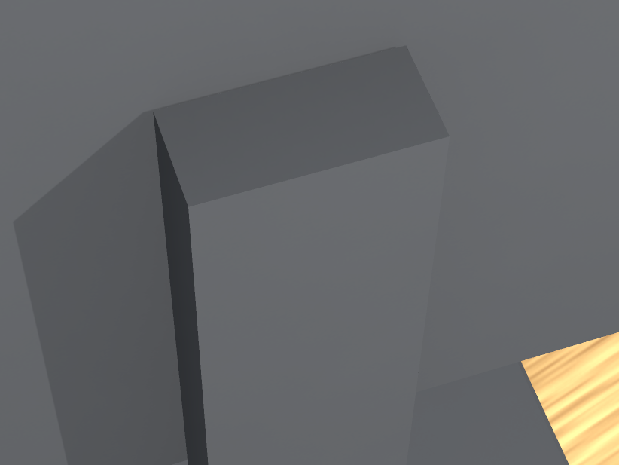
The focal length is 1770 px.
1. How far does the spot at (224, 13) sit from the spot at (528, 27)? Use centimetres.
Approximately 7.4 centimeters
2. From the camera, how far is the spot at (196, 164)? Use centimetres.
Approximately 35.2 centimeters
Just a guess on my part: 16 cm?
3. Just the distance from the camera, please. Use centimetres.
Approximately 35.2 centimeters
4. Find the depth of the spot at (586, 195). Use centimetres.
Approximately 44.8 centimeters
